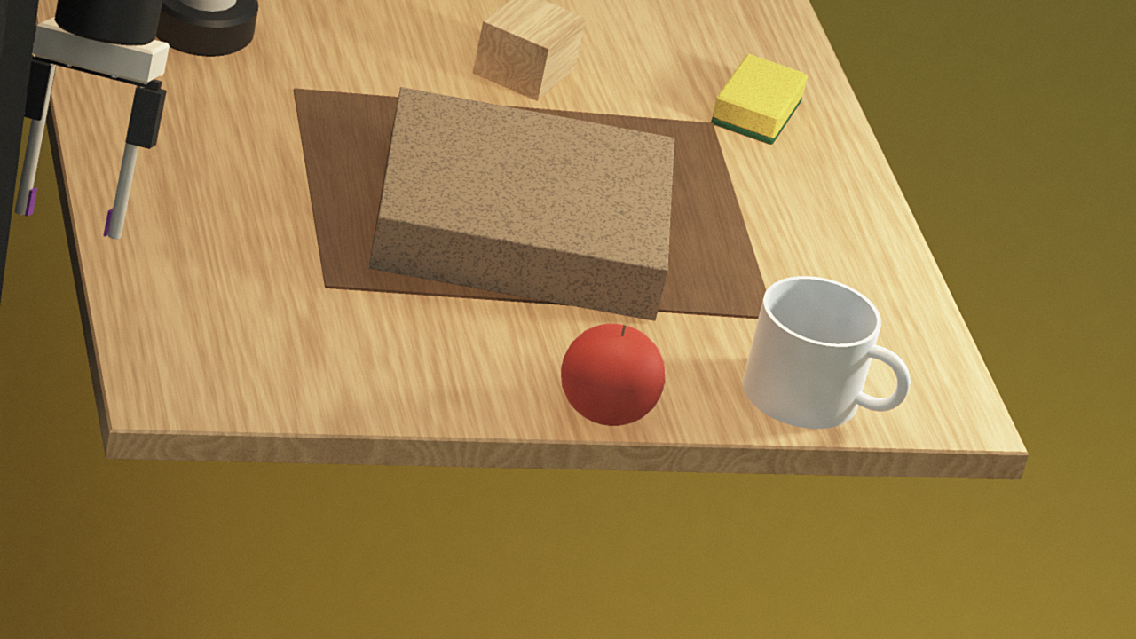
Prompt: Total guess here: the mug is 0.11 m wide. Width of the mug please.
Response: around 0.12 m

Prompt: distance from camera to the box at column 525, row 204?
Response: around 3.03 m

